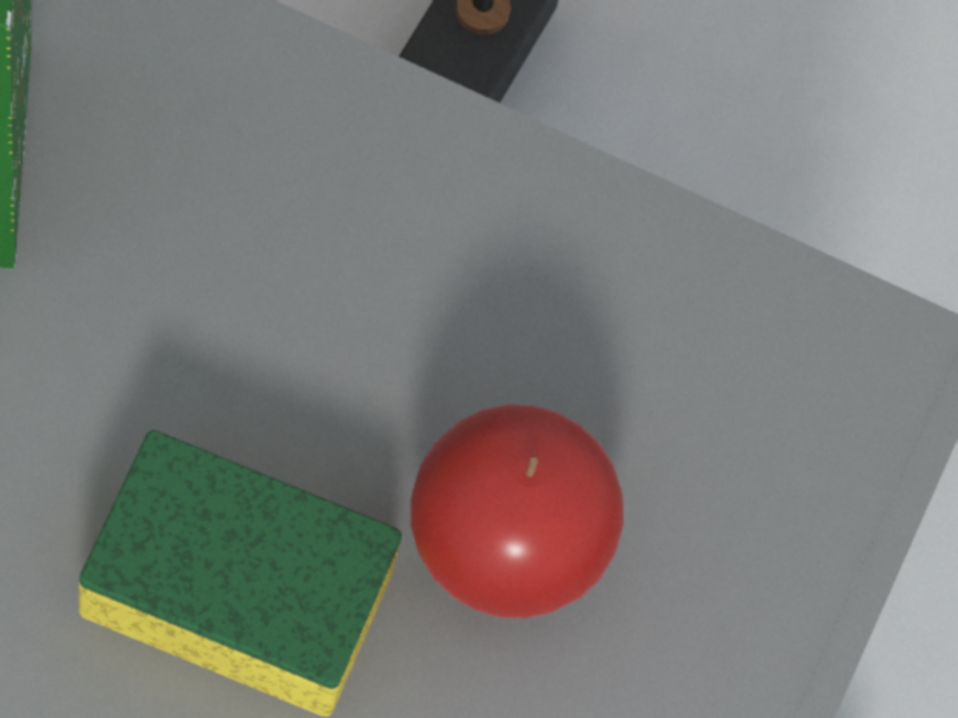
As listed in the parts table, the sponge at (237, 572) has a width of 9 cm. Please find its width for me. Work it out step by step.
Actual span ~ 9.0 cm (given)
There's nothing to calculate: the width is 9.0 cm.
